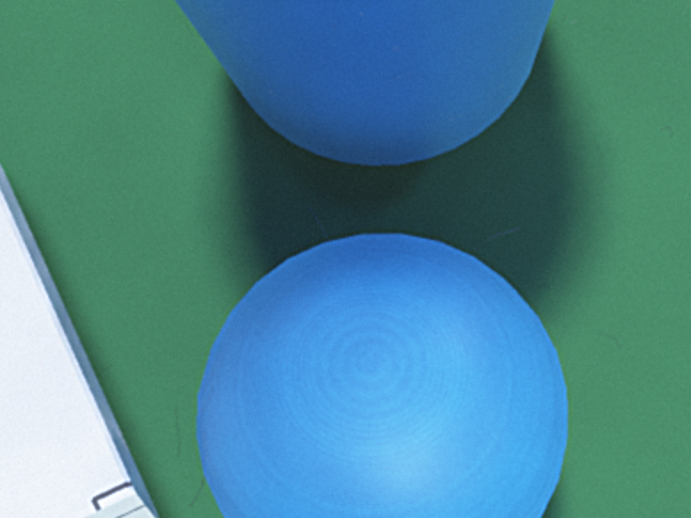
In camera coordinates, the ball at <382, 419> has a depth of 28.6 cm.
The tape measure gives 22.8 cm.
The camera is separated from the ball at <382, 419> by 22.8 cm.
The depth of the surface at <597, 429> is 27.1 cm.
